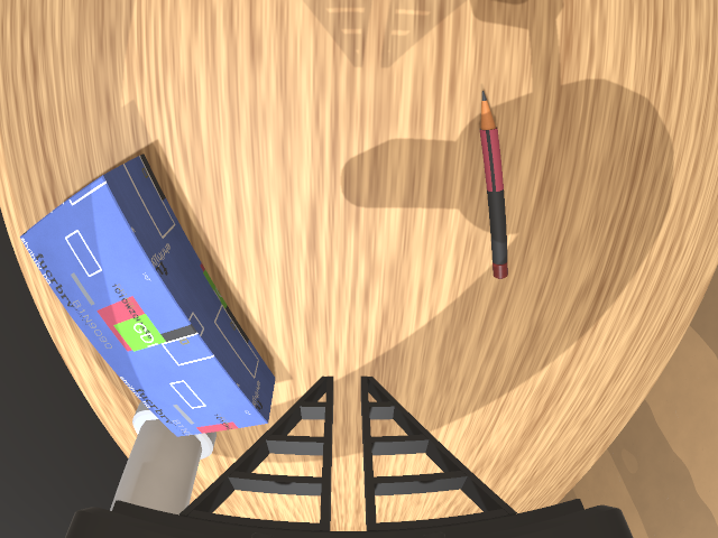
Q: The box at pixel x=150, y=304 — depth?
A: 7.5 inches
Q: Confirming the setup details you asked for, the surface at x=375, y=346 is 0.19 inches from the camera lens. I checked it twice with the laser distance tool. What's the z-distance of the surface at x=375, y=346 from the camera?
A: That 0.19 inches doesn't fit this picture. I'd estimate 11 inches.
